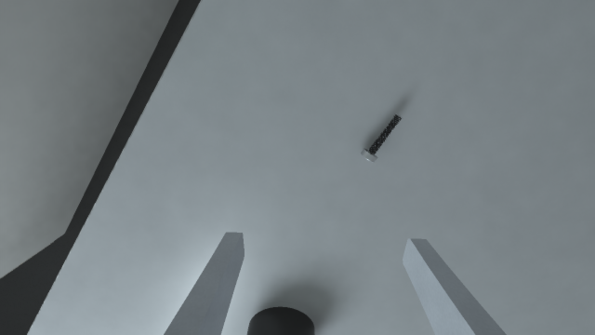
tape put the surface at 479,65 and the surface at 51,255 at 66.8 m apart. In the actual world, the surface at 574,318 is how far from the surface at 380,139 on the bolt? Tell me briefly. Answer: That's roughly 15.1 in.
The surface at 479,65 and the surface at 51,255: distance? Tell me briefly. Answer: Roughly 66.8 in. The 66.8 m figure must have the wrong number or unit.
